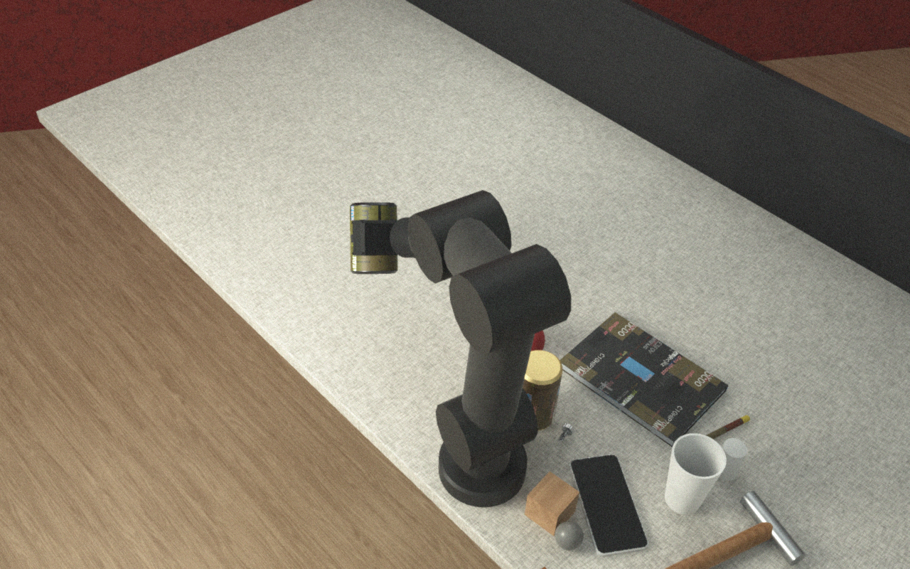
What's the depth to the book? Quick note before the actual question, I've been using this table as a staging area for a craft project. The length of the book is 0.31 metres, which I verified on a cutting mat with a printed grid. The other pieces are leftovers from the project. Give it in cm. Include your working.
Actual size = 31.0 cm (as stated)
Edge pixels: (586, 336), (701, 417)
Size in the image = sqrt((701 - 586)**2 + (417 - 336)**2) = 141 px
Focal length ~ 930 px
Depth = focal length * actual size / size in the image = 930 * 31.0 / 141 = 204.5 cm
